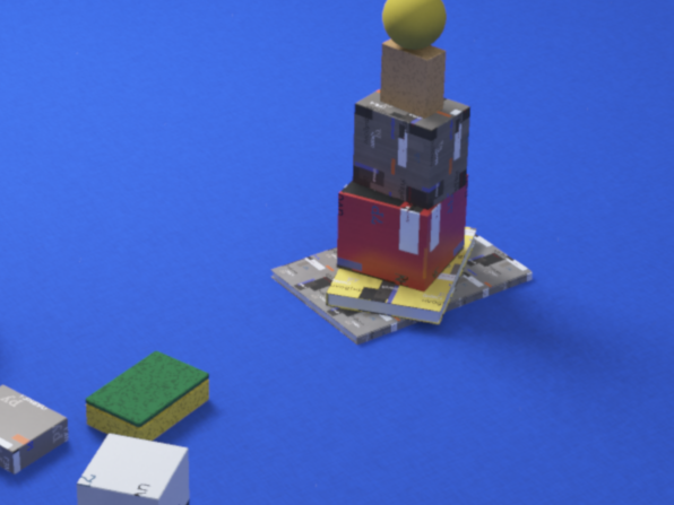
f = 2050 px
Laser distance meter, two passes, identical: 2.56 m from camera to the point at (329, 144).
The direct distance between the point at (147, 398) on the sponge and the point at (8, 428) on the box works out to 0.14 m.
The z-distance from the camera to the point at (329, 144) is 2.56 m.
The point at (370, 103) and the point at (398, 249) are 0.16 m apart.
